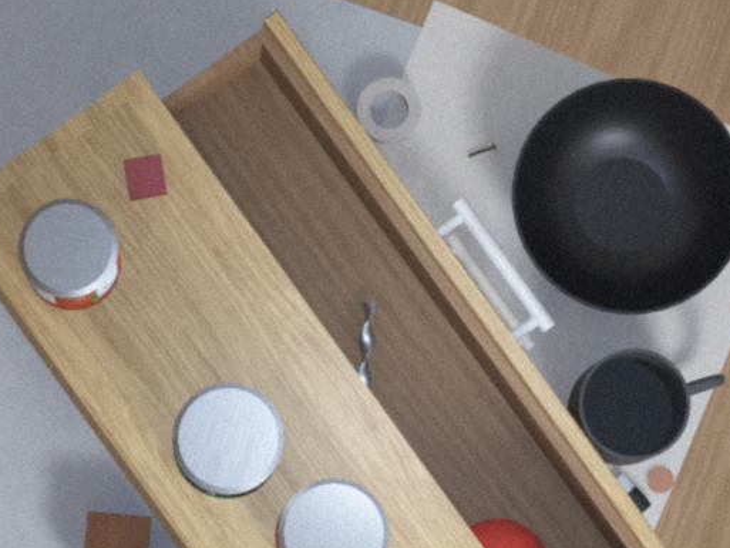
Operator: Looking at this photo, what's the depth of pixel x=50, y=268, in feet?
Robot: around 10 feet
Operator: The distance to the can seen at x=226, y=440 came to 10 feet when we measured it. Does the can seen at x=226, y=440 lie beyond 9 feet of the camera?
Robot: yes
